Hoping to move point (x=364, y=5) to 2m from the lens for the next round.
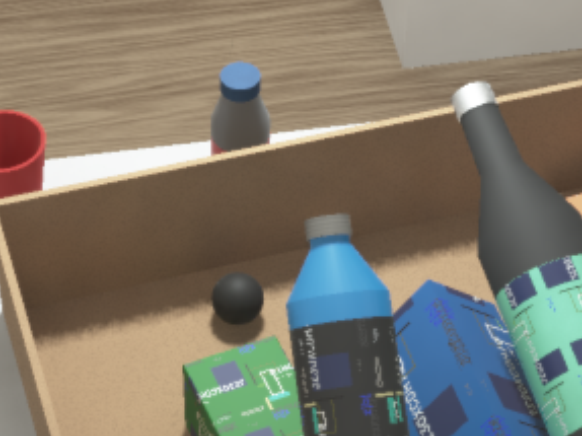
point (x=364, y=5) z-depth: 3.07m
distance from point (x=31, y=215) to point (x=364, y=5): 1.81m
